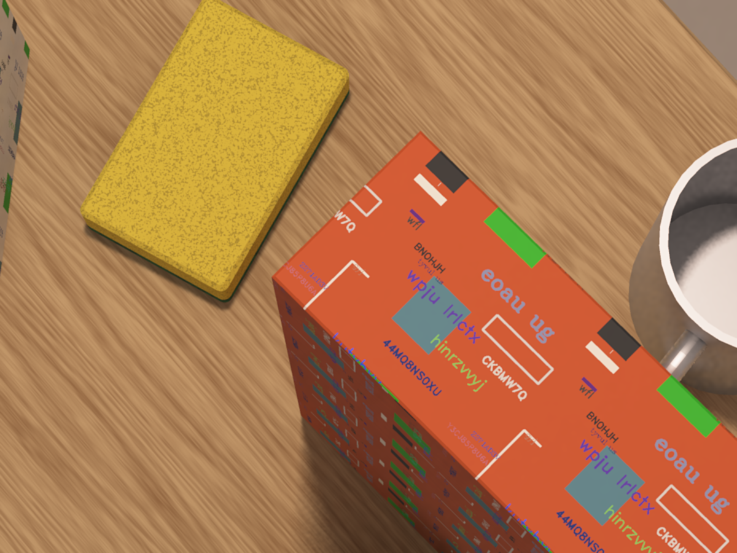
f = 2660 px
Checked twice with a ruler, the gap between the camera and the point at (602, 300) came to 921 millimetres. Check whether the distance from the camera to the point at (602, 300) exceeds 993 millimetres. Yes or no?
no
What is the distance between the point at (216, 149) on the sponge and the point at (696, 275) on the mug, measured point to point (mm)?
171 millimetres
